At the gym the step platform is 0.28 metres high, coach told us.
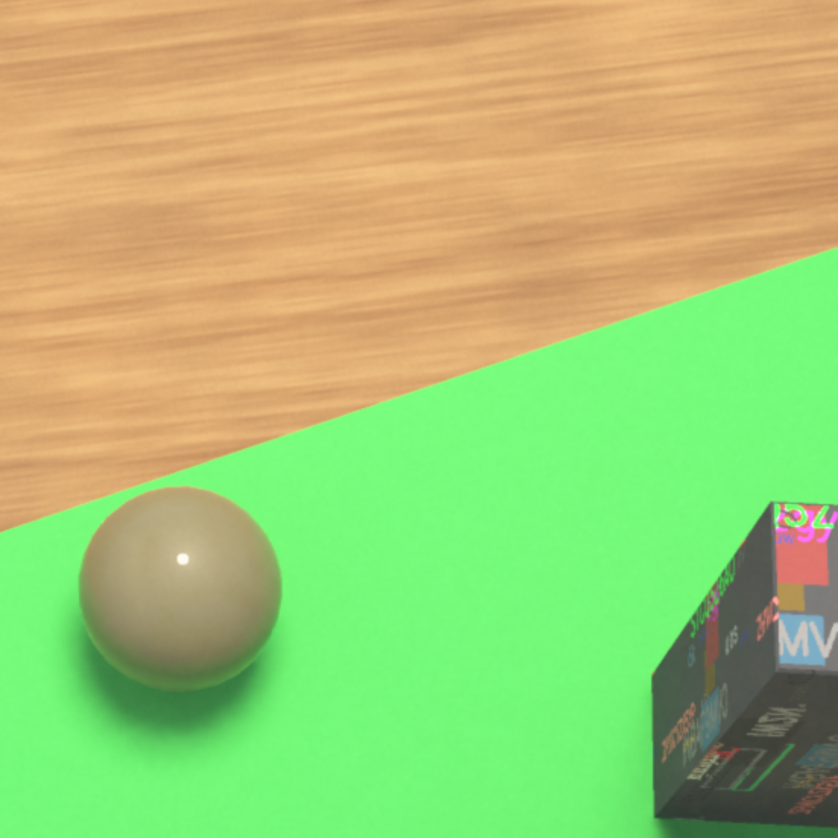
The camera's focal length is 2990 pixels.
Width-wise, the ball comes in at 0.055 metres.
